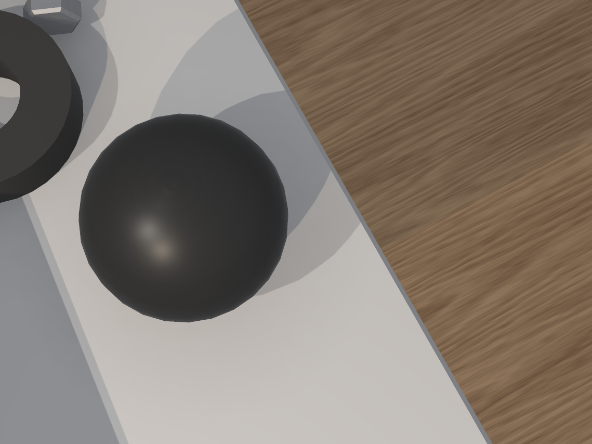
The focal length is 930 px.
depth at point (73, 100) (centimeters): 33.1
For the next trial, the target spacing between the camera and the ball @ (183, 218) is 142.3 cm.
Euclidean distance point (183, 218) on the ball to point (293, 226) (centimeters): 7.4
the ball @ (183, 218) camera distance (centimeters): 26.6
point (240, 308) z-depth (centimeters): 32.5
